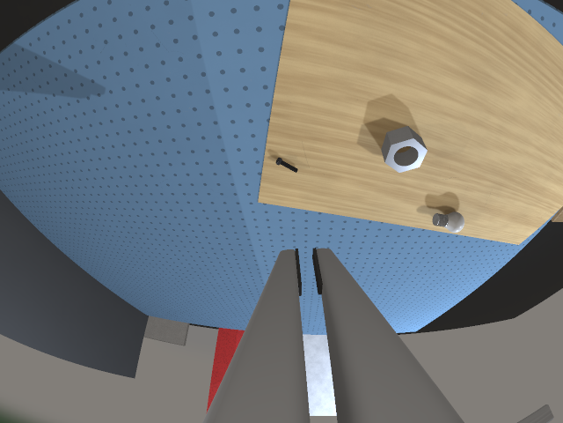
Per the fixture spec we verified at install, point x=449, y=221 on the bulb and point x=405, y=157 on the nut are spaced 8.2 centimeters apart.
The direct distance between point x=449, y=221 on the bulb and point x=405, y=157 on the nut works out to 8.2 centimeters.
